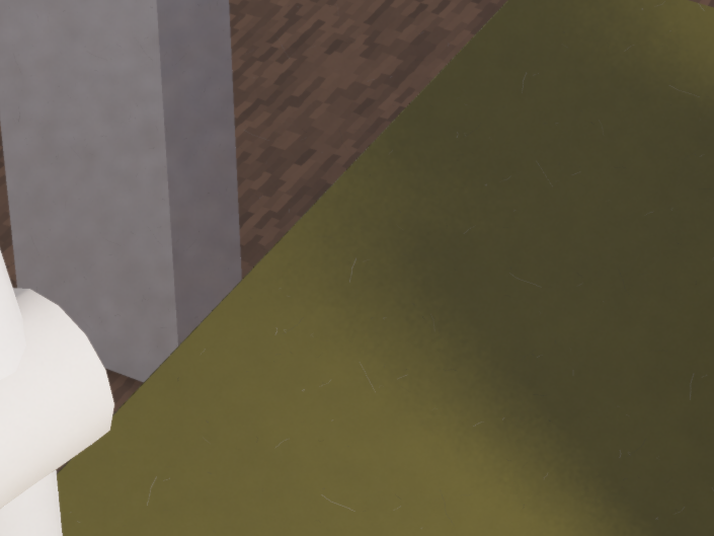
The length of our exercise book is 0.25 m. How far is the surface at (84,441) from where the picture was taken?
1.3 m

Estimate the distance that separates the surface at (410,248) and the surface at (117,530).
0.25 m

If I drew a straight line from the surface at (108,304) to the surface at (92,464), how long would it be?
1.17 m

